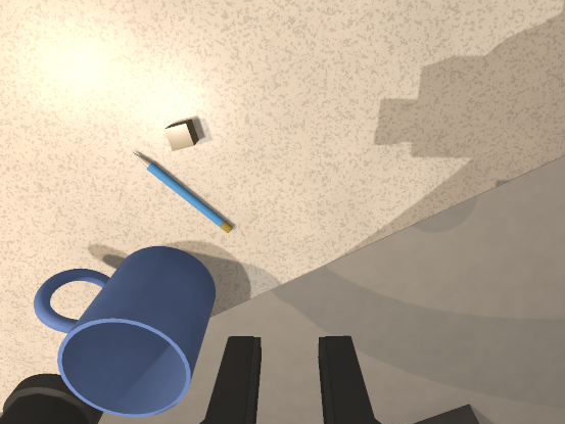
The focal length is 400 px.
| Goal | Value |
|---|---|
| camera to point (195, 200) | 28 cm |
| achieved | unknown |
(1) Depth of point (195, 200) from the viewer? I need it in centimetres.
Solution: 32 cm.
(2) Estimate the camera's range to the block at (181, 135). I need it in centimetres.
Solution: 28 cm.
